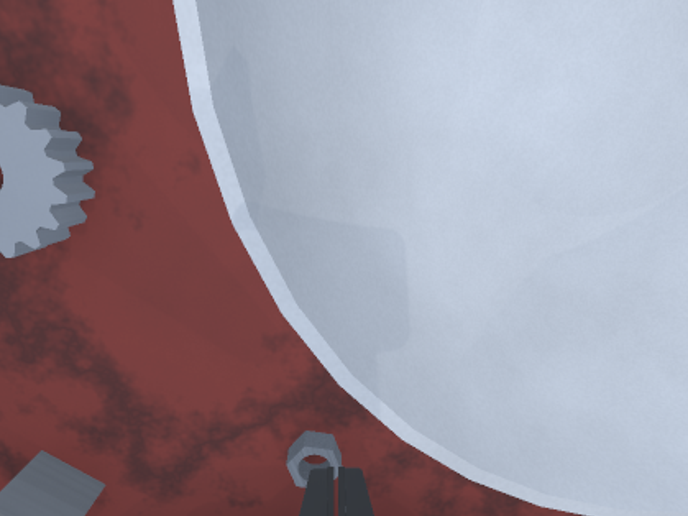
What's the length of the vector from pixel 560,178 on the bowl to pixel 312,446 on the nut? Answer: 10.9cm or so.
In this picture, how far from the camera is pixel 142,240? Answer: It's roughly 12.5cm from the lens.
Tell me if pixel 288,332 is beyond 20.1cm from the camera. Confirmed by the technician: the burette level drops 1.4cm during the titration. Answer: no
